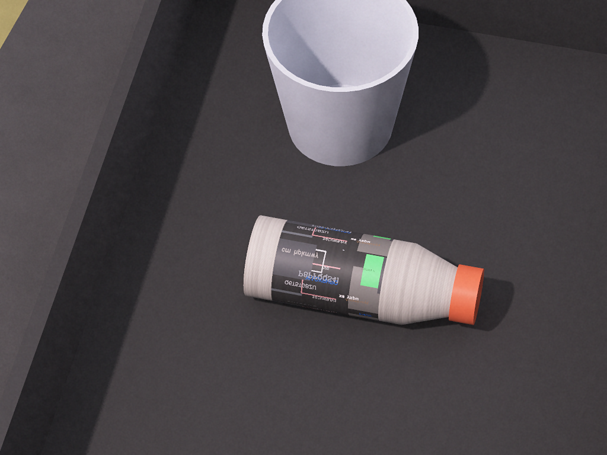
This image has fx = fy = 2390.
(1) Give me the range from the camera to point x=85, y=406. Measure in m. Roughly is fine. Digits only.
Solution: 1.2
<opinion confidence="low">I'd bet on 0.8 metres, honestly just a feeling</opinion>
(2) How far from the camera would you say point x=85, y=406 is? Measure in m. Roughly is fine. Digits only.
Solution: 1.2
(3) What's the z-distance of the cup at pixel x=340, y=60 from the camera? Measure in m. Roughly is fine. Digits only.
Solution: 1.4
